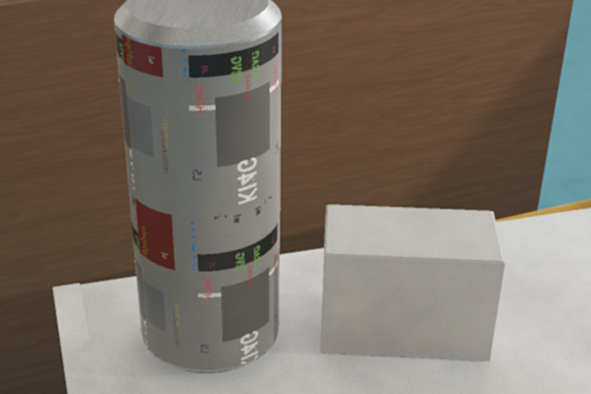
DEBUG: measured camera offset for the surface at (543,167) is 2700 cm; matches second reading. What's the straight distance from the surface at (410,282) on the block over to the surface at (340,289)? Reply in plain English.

That's roughly 2.5 cm.

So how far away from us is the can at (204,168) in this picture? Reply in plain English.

That's 31.1 cm.

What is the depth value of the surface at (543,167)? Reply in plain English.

That 2700 cm doesn't fit this picture. I'd estimate 149.6 cm.

